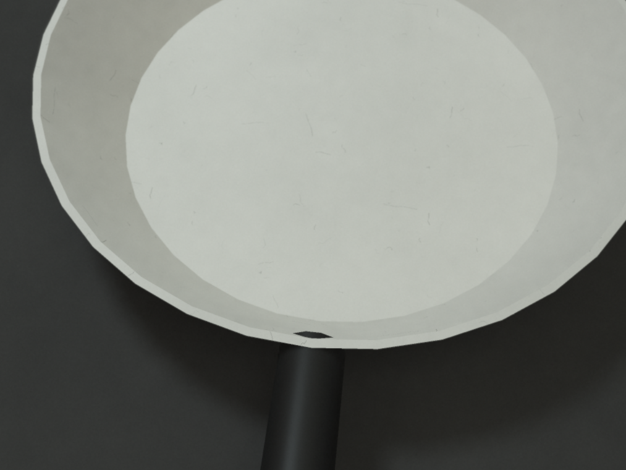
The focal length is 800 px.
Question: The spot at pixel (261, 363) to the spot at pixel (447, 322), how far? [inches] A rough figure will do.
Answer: 3

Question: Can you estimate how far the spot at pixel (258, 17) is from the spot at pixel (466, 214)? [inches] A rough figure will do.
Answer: 6

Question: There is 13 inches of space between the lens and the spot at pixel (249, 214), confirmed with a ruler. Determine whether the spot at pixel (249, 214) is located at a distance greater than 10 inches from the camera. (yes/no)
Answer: yes

